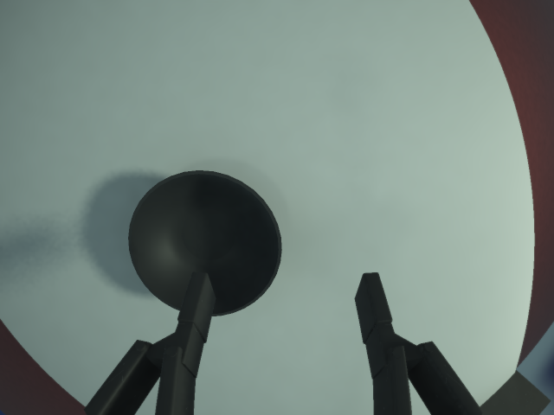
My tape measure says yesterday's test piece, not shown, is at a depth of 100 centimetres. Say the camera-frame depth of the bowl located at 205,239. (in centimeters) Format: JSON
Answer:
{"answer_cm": 25.5}
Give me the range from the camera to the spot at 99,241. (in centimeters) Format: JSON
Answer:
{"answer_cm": 24.1}
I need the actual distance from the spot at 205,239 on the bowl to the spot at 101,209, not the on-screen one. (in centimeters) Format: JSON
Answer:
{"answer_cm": 12.3}
